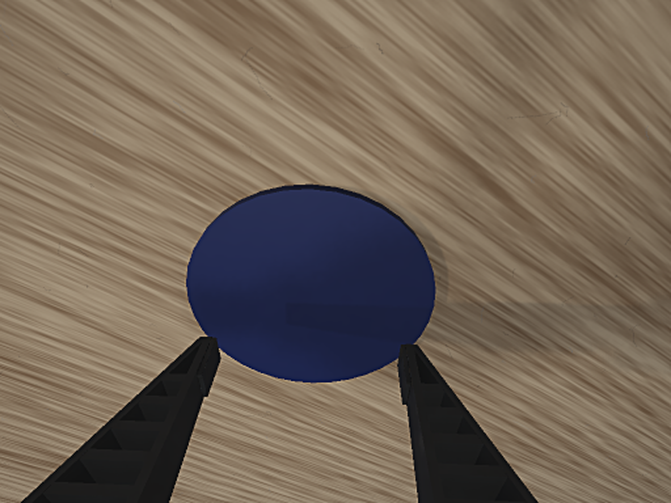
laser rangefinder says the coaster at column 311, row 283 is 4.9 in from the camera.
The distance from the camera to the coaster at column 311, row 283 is 4.9 in.
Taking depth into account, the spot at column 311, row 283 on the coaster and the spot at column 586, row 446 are 6.4 in apart.
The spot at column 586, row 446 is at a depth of 7.1 in.
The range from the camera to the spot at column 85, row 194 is 4.4 in.
